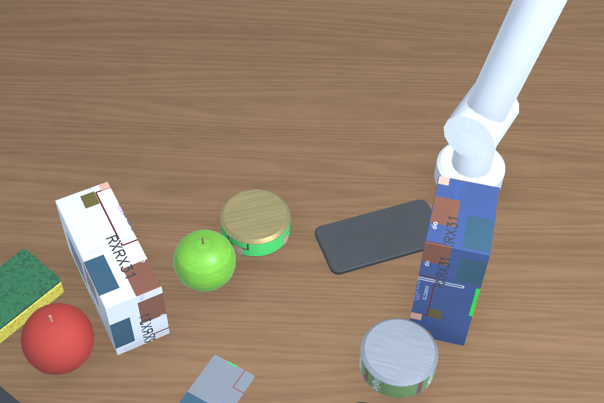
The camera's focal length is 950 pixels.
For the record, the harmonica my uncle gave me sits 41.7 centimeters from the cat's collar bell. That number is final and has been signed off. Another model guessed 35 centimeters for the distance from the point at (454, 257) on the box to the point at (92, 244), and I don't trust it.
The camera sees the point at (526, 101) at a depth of 133.5 centimeters.
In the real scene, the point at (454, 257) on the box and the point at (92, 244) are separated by 39.4 centimeters, point to point.
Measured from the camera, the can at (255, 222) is 114.8 centimeters away.
